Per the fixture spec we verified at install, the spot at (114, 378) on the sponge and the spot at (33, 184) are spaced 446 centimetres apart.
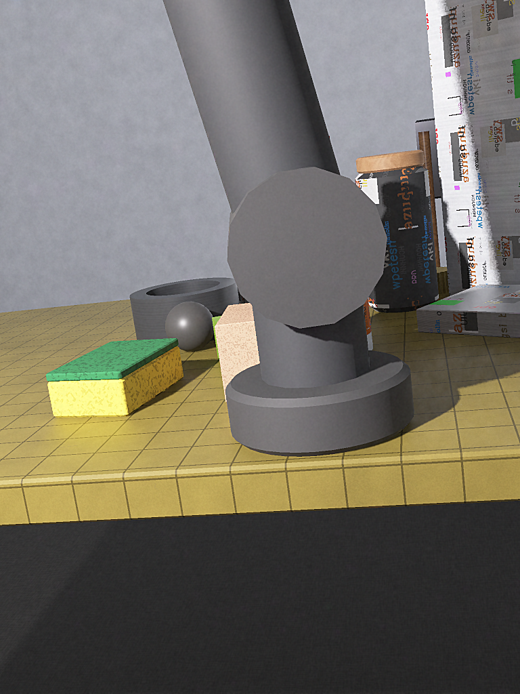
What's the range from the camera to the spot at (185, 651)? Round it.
roughly 192 centimetres
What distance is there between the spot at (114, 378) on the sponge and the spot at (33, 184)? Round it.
446 centimetres
